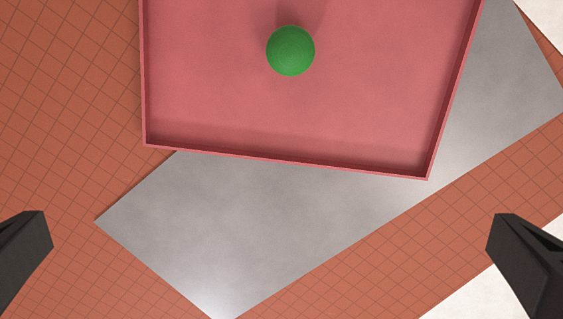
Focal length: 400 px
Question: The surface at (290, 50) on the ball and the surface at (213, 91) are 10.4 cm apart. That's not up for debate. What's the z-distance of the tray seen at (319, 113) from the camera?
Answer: Approx. 42.1 cm.

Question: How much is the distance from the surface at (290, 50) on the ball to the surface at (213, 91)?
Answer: 10.4 cm.

